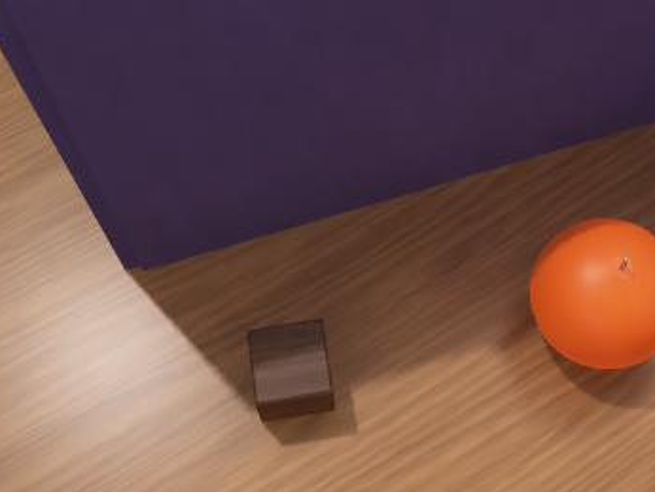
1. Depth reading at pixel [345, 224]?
54cm
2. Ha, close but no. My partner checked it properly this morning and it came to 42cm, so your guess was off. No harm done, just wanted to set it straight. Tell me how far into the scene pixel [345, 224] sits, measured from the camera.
42cm
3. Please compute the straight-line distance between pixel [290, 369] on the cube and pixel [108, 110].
11.9cm
